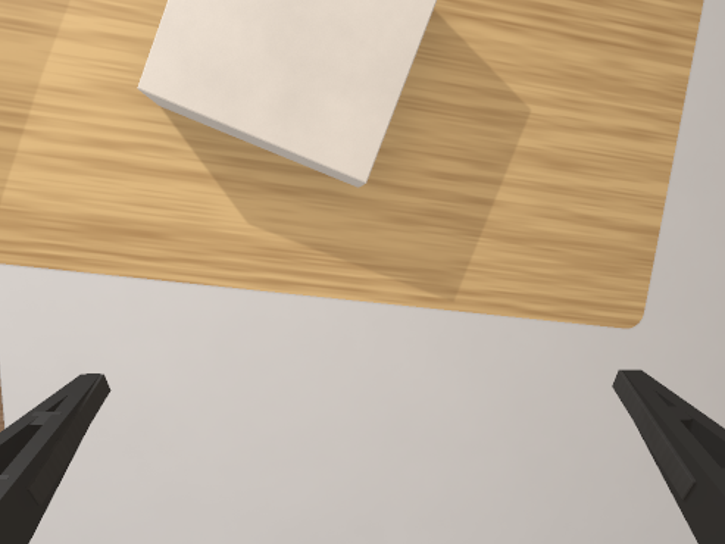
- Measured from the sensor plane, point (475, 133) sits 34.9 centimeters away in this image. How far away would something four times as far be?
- 139.6 centimeters
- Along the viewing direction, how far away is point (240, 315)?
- 34.2 centimeters
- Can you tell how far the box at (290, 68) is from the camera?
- 28.4 centimeters
